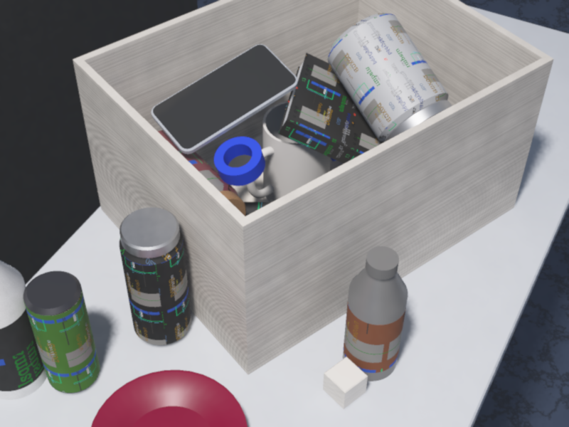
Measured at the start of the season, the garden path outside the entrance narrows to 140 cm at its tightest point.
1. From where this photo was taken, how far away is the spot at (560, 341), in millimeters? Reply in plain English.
The depth is 2055 mm.
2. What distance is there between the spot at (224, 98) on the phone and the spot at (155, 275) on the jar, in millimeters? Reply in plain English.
~238 mm
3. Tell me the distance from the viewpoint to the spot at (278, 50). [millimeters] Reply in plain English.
About 1117 mm.
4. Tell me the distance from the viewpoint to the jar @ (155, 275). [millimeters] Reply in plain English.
Somewhere near 871 mm.
